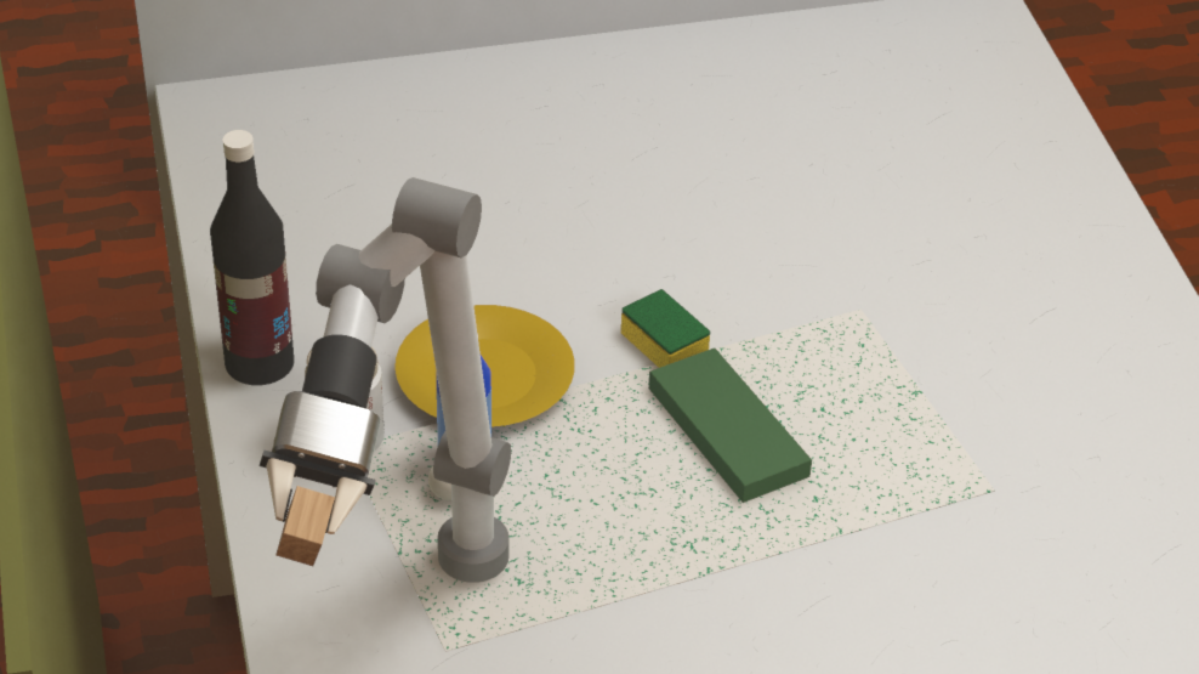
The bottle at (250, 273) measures 0.08 meters across.
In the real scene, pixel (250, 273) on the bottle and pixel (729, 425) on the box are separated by 0.52 meters, point to point.
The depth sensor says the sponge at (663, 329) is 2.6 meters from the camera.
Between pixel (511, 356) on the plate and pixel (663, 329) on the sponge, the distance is 0.17 meters.
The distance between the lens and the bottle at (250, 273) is 2.49 meters.
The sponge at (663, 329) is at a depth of 2.6 meters.
